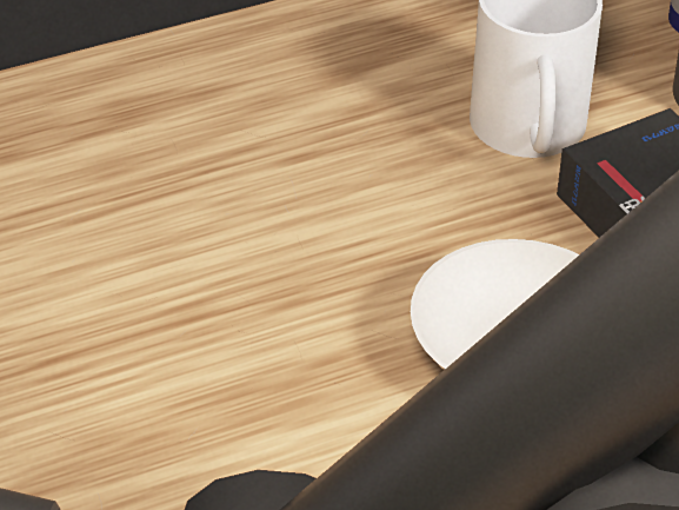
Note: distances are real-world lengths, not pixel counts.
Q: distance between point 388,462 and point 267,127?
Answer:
530 millimeters
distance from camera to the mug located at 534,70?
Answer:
1304 millimeters
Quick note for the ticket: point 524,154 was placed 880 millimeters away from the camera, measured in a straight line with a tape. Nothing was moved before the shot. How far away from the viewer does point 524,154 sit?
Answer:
880 millimeters
